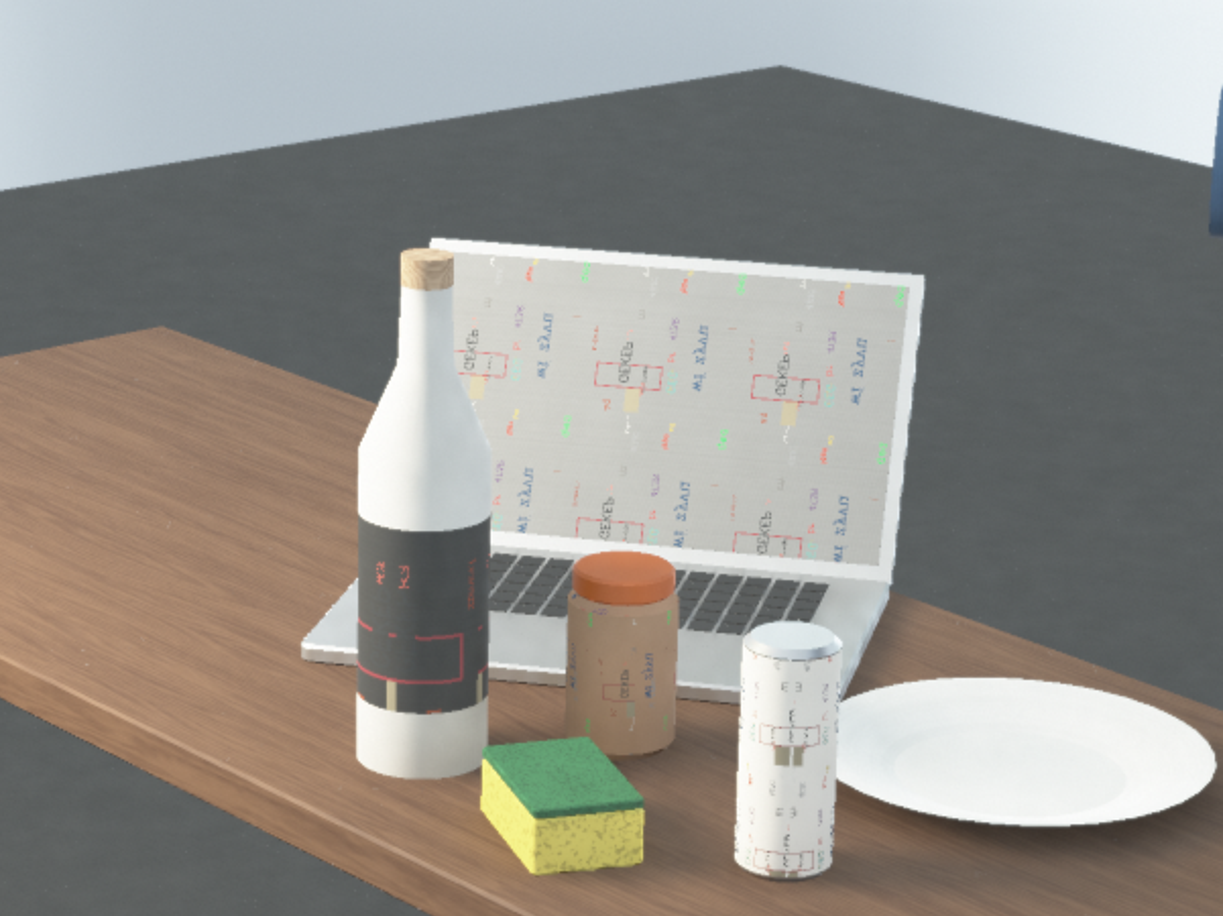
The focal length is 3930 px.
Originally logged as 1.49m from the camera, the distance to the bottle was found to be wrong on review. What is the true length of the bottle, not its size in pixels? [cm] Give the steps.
Distance from the camera ~ 222.7 cm
Endpoints: (423, 778), (426, 249)
Apparent size = sqrt((426 - 423)**2 + (778 - 249)**2) = 529 px
True size = distance from the camera * apparent size / focal length = 222.7 * 529 / 3930 = 30.0 cm
